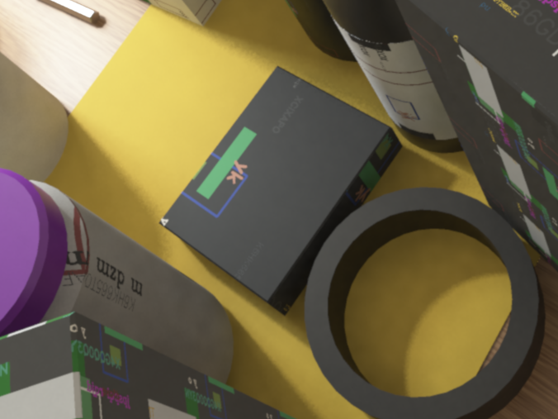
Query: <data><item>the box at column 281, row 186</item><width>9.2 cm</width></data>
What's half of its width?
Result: 4.6 cm
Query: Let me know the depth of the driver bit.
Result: 52.2 cm
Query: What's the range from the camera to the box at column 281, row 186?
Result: 40 cm
